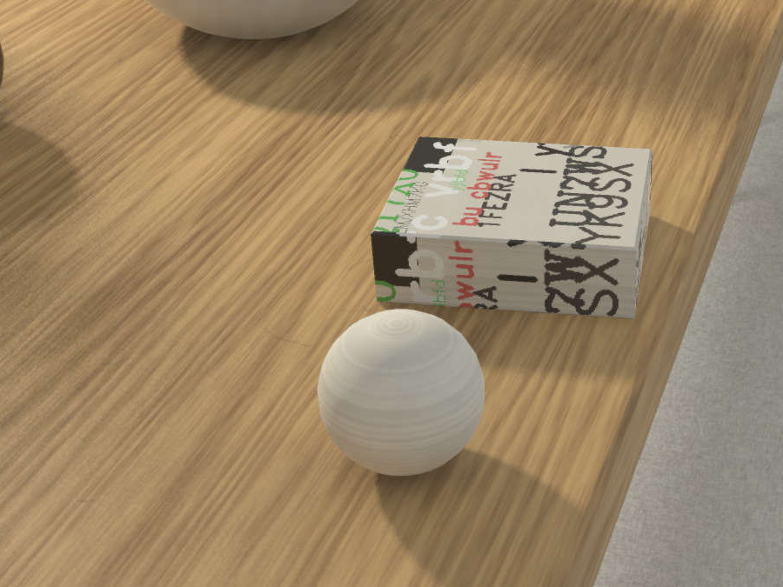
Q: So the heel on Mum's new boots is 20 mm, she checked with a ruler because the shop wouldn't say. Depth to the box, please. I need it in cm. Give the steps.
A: Physical span ≈ 8.2 cm
Opposite edges: (380, 216), (645, 234)
Span in the image = √((645 - 380)² + (234 - 216)²) = 266 px
Focal length ≈ 1350 px
Depth = focal length · physical span / span in the image = 1350 · 8.2 / 266 = 41.6 cm
